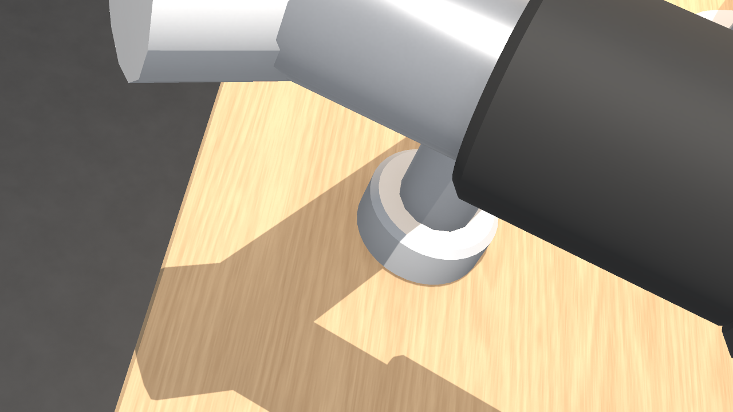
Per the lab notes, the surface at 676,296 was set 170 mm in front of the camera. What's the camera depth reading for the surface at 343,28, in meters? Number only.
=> 0.173
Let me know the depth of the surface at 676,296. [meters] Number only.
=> 0.17
